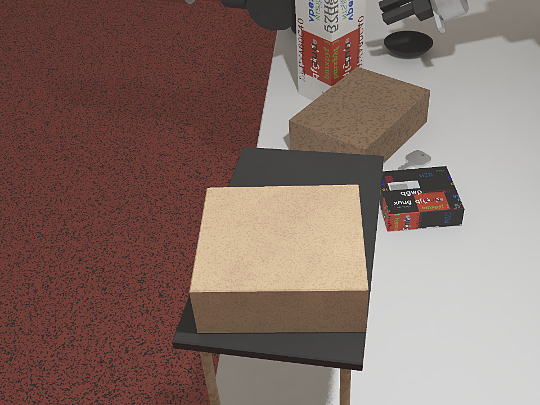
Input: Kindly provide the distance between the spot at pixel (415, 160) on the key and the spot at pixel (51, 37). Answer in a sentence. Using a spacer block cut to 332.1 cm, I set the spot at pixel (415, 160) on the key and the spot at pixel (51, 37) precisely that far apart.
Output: It's 332.1 cm.
